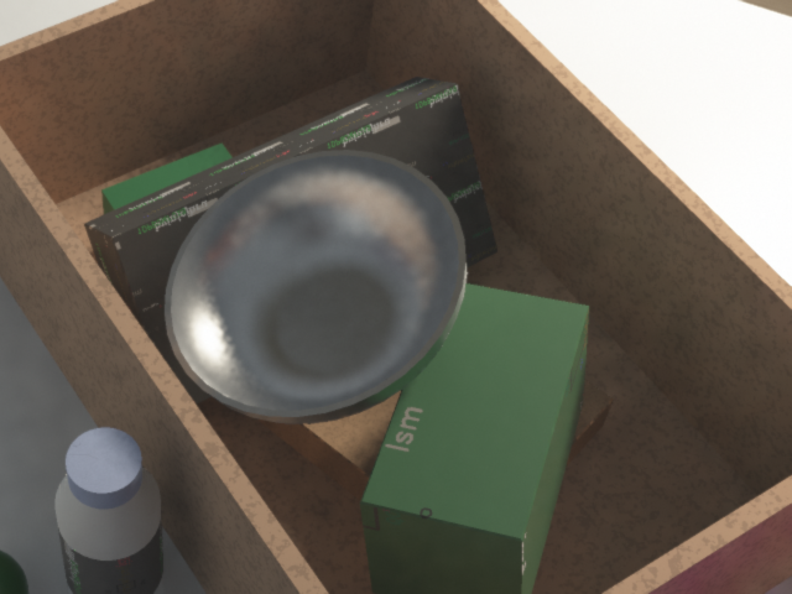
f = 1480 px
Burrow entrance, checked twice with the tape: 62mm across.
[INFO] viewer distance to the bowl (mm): 675
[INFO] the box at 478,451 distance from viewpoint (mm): 599
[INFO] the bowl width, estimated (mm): 133
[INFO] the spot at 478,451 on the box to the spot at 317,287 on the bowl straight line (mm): 119
